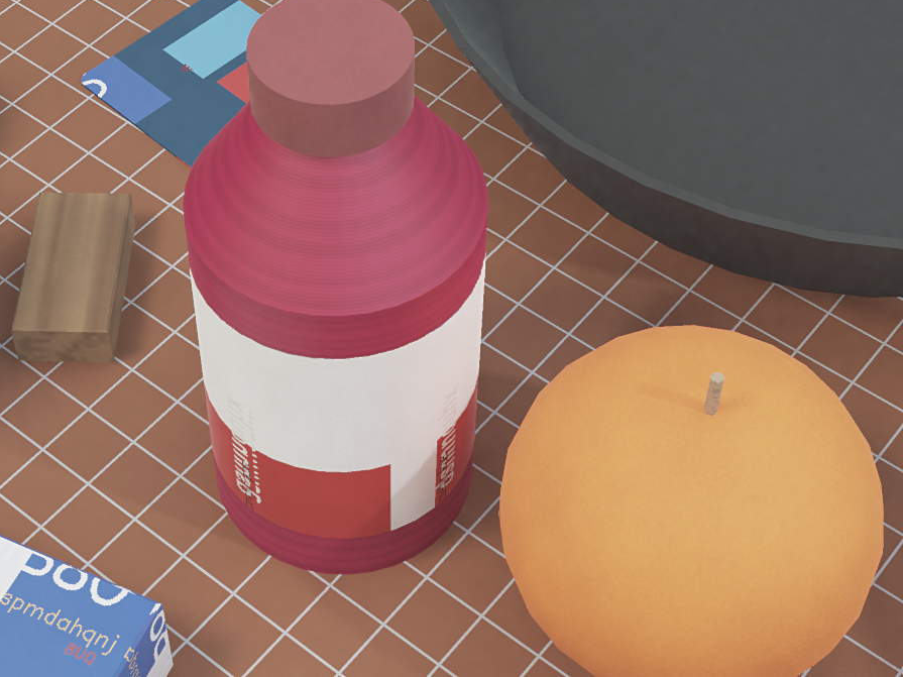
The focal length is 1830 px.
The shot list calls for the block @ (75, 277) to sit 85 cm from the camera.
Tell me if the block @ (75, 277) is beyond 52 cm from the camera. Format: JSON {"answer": false}
